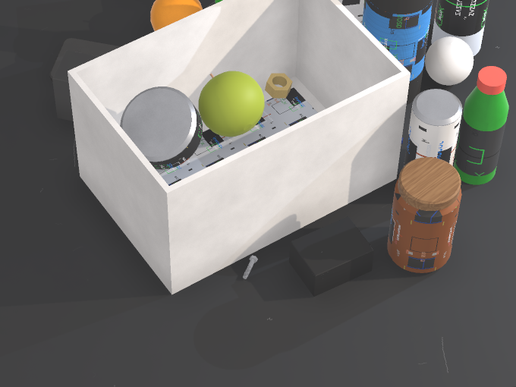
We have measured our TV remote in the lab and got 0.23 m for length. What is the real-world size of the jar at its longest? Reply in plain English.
I'd say 0.13 m.

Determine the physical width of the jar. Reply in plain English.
About 0.07 m across.

